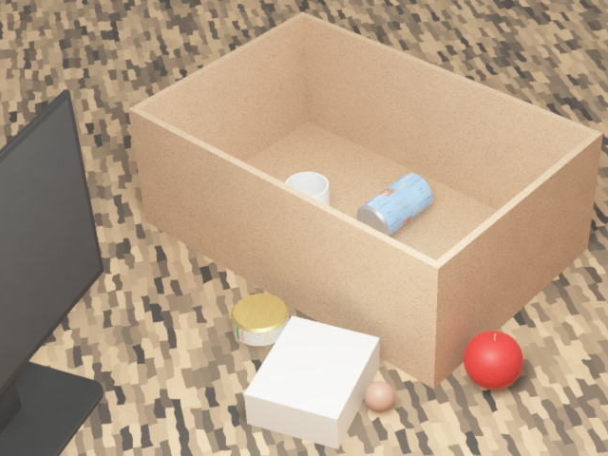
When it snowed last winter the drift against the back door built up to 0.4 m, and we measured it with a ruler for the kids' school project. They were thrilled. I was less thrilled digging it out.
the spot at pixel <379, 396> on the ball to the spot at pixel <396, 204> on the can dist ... 0.4 m
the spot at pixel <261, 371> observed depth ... 1.6 m
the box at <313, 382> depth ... 1.6 m
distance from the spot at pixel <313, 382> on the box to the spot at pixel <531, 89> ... 0.9 m
